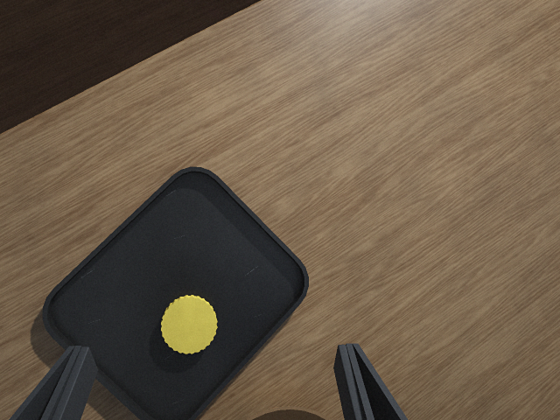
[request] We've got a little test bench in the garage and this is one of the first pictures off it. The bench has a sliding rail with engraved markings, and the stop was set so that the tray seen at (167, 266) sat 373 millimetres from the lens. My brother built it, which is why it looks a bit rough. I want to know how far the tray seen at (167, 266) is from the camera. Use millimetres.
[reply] 373 millimetres
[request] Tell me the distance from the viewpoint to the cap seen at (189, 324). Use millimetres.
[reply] approximately 363 millimetres
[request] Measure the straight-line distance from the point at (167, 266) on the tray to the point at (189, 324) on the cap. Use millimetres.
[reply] approximately 61 millimetres
